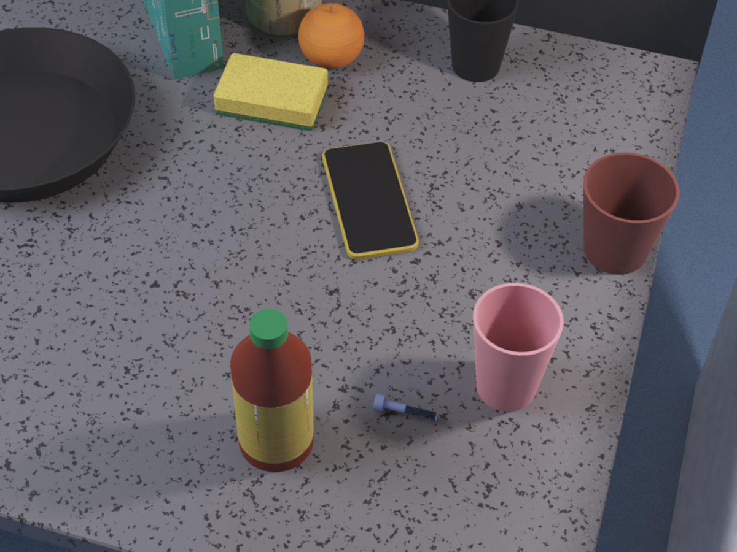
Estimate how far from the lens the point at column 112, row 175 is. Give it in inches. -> approximately 54 inches
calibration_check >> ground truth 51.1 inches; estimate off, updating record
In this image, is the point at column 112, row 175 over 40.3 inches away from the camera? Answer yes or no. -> yes
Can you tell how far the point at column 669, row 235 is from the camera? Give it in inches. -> approximately 79.9 inches
